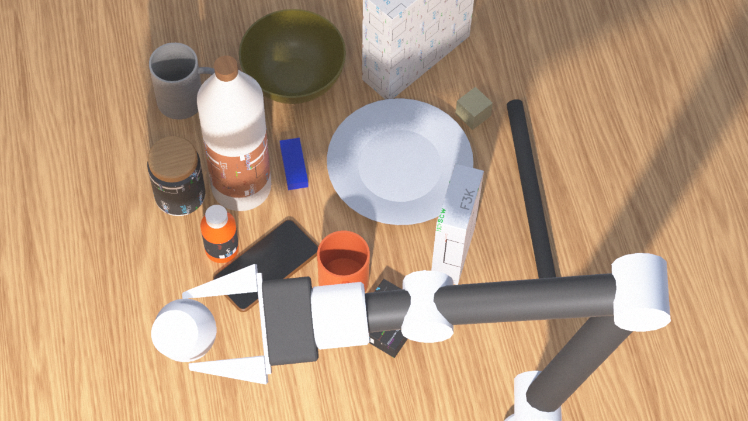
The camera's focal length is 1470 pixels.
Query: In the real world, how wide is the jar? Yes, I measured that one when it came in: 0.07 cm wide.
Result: That 0.07 cm doesn't fit this picture. I'd estimate 0.07 m.
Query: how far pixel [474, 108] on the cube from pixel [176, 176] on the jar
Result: 0.46 m.
